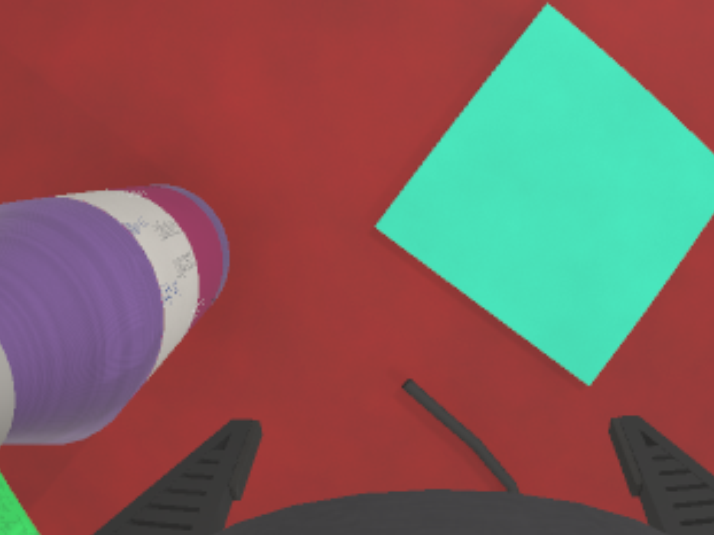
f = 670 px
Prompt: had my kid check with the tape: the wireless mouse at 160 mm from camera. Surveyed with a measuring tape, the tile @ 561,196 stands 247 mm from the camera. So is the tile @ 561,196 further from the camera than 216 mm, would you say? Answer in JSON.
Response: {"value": true}

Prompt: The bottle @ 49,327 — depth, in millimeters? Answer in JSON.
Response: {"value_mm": 110}

